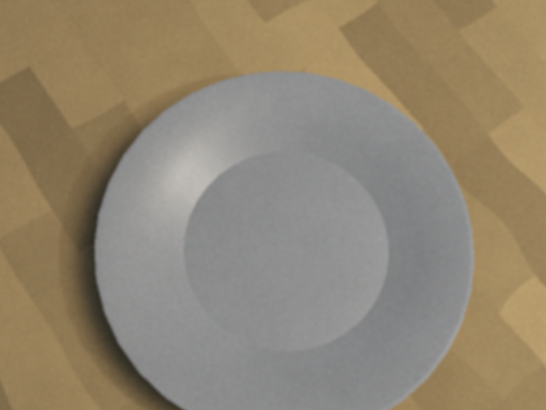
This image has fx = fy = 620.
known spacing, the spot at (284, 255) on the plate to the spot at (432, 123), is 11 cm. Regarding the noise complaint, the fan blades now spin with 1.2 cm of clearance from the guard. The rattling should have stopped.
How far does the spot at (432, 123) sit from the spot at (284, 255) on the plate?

It comes to 11 cm.

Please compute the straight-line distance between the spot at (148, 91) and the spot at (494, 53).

Straight line: 19.5 cm.

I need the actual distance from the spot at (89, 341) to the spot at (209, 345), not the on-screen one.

It comes to 5.5 cm.

